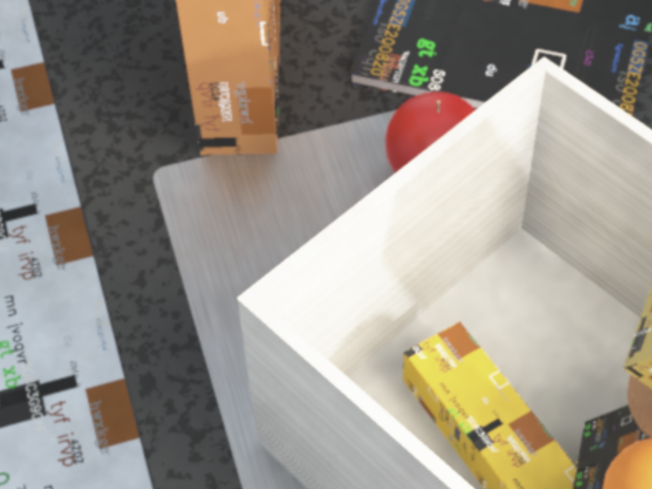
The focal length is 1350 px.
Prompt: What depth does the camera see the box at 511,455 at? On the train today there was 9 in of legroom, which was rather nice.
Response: Around 32.9 in.

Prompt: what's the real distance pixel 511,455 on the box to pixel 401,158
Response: Around 9.5 in.

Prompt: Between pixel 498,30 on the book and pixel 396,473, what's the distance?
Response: Around 18.8 in.

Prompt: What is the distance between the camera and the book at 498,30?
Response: Around 42.9 in.

